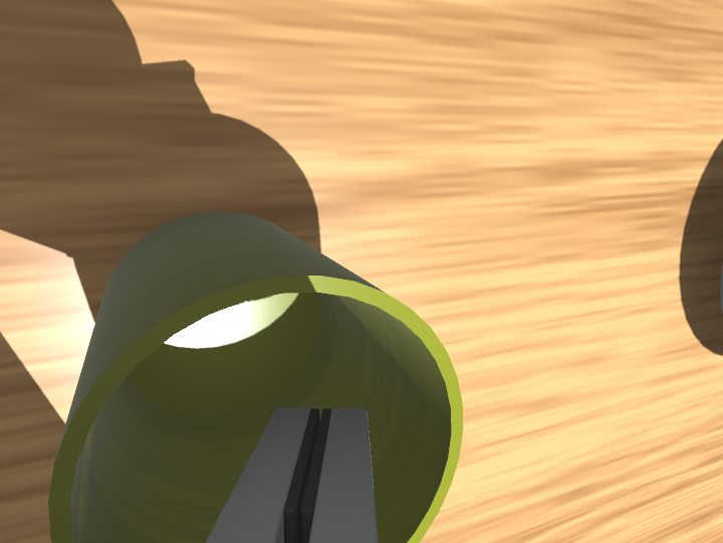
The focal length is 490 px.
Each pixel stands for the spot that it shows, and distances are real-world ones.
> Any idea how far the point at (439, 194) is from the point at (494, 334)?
0.073 meters.
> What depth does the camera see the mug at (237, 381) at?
0.175 meters.
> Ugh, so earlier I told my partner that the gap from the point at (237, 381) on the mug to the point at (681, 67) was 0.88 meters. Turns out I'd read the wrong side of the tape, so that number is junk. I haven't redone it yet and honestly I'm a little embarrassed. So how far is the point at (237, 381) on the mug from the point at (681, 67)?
0.246 meters.
